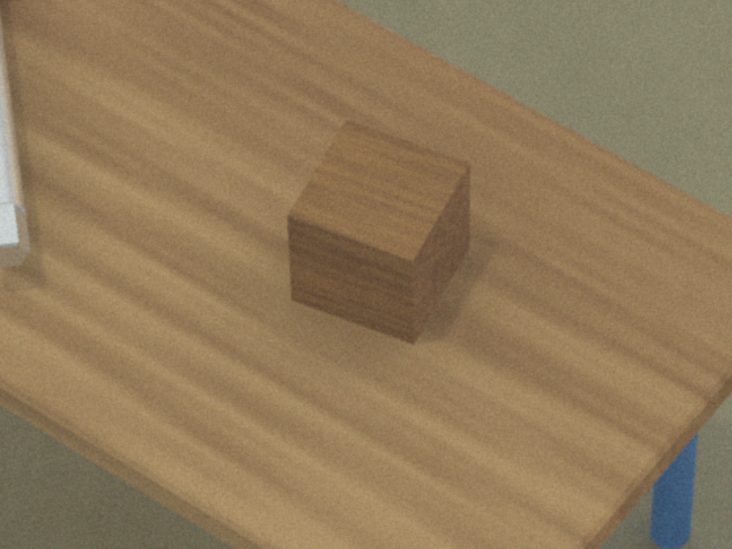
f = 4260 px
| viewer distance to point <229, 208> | 82 centimetres |
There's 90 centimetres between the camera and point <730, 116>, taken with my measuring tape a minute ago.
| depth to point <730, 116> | 90 centimetres |
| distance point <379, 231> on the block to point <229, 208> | 4 centimetres |
